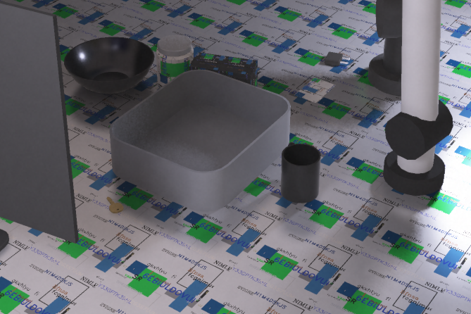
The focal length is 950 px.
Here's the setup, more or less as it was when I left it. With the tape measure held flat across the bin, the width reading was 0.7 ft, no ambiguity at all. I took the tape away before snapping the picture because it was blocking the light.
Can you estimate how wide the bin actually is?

You said it's 0.7 ft.

